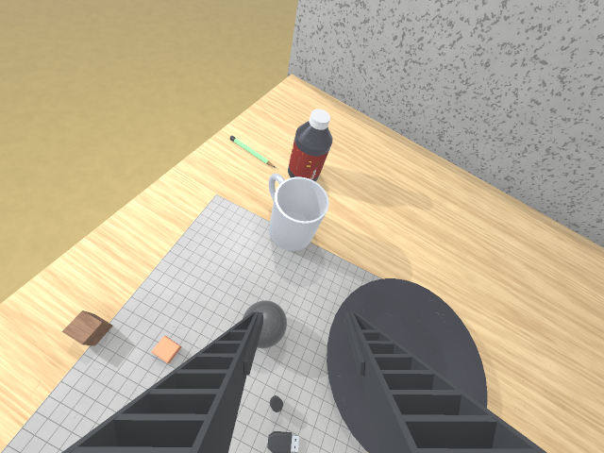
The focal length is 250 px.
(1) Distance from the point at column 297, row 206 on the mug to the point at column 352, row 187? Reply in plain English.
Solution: Between the point at column 297, row 206 on the mug and the point at column 352, row 187, the distance is 5.4 inches.
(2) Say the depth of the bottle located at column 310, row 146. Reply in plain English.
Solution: The distance from the camera to the bottle located at column 310, row 146 is 15.5 inches.
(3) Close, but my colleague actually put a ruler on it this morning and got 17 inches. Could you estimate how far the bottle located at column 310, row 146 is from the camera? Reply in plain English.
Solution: The range from the camera to the bottle located at column 310, row 146 is 17 inches.
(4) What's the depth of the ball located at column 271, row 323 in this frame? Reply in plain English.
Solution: Relative to the camera, the ball located at column 271, row 323 sits at a depth of 12.7 inches.
